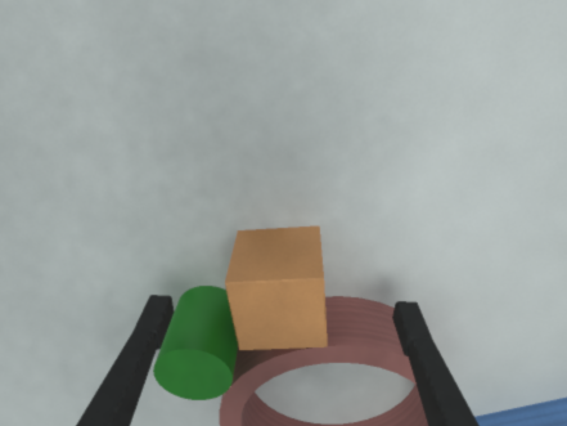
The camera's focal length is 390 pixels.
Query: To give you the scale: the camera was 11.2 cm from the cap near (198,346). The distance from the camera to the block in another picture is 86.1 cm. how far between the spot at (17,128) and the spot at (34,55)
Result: roughly 2.2 cm
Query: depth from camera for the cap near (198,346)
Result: 11.2 cm
